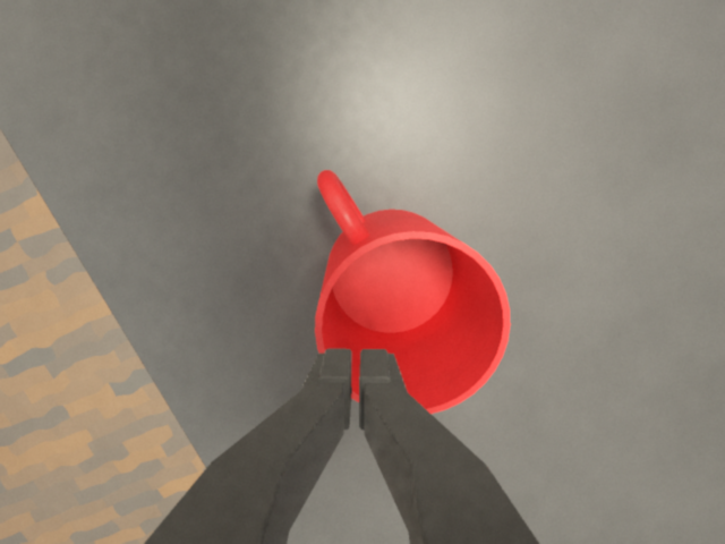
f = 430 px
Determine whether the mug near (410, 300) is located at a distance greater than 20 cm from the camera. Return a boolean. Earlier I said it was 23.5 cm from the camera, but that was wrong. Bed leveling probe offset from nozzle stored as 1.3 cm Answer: true
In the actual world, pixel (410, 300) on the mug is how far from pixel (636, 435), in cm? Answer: 20.8 cm
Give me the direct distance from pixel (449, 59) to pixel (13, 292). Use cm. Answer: 144.9 cm
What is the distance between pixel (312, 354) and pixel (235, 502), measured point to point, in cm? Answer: 24.4 cm
